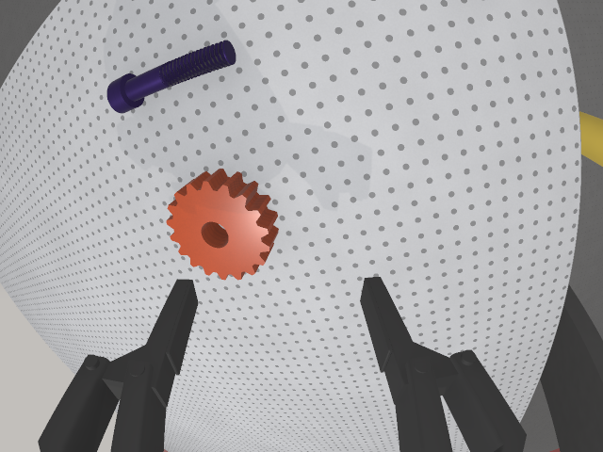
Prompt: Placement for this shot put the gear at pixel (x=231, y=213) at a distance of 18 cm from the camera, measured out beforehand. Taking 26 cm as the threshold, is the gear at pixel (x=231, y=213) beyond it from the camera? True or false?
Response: false

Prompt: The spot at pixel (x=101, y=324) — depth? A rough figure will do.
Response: about 34 cm

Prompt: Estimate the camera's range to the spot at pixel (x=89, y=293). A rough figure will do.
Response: about 31 cm

